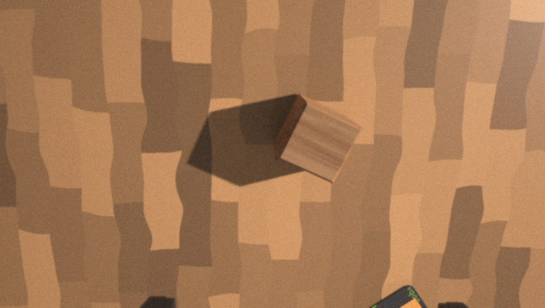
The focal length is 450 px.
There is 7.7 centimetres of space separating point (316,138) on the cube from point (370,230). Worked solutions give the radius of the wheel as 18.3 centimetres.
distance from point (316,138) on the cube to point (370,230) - 7.7 centimetres
